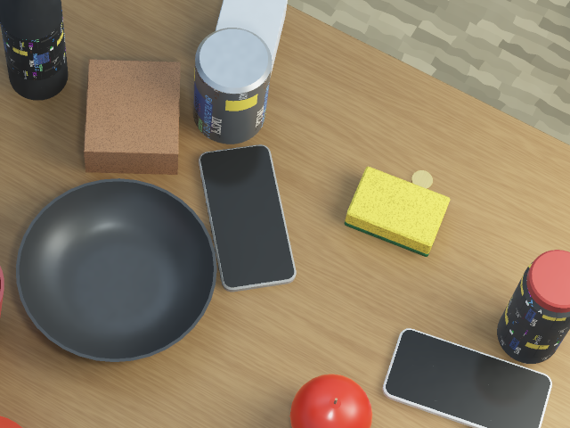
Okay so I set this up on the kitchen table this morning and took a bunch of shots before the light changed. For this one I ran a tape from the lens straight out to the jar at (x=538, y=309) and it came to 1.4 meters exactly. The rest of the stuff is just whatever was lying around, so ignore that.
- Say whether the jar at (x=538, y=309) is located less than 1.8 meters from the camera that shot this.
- Yep
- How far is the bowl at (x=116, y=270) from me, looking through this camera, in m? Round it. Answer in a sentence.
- The depth is 1.5 meters.
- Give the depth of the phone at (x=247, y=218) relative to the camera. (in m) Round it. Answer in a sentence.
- That's 1.5 meters.
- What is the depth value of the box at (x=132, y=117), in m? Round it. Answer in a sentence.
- The camera is 1.5 meters from the box at (x=132, y=117).
